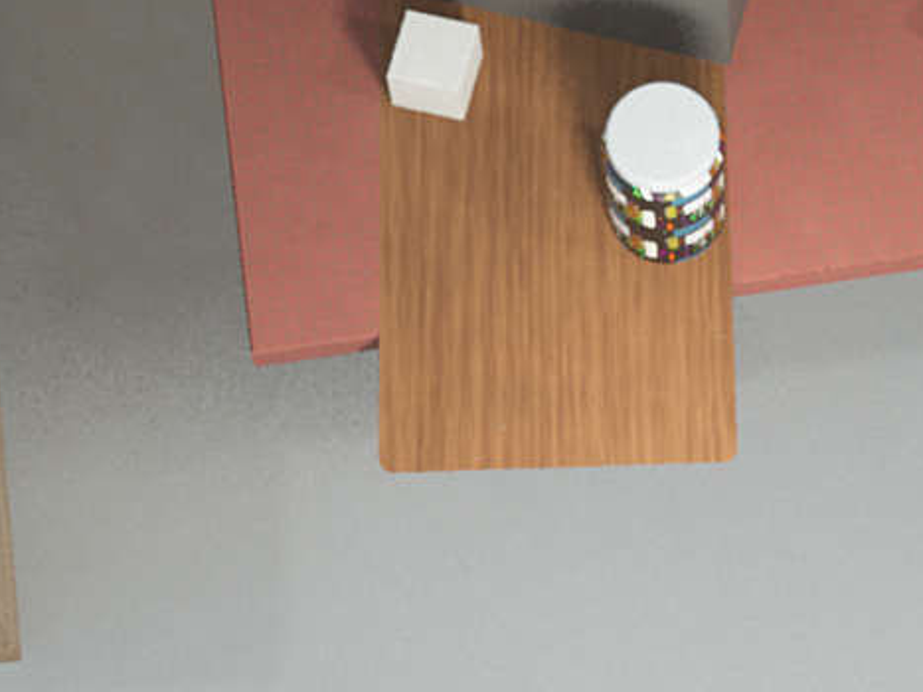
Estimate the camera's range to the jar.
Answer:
303 cm.
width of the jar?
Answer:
8 cm.
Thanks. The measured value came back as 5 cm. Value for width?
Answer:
5 cm.
